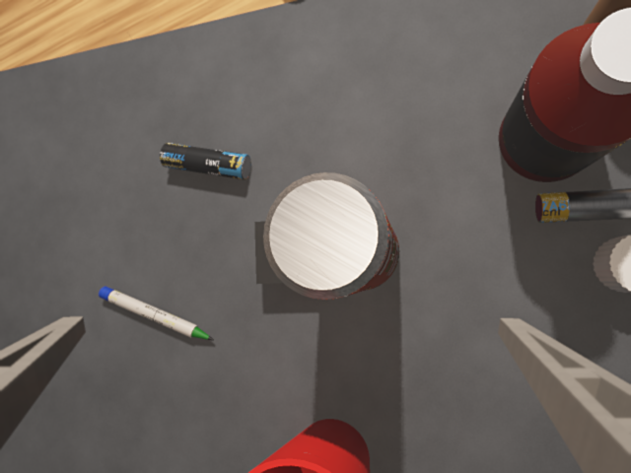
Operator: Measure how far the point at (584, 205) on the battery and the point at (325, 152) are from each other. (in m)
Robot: 0.167
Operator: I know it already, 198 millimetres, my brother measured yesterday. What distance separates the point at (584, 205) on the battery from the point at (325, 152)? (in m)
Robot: 0.198
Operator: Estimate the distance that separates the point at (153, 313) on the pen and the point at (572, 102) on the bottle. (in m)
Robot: 0.345
